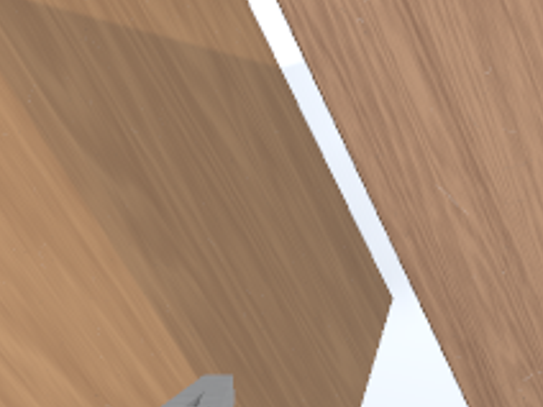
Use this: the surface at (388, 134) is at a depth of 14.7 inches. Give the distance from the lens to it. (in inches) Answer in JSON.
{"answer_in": 14.7}
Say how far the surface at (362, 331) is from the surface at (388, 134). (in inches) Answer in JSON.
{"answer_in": 32.8}
